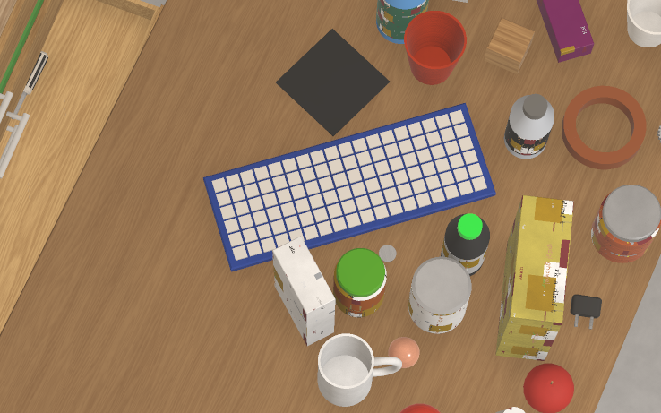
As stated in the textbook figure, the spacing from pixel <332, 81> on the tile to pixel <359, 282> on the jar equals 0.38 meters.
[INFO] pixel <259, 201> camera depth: 3.25 meters.
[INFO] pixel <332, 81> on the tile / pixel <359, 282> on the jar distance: 0.38 meters.
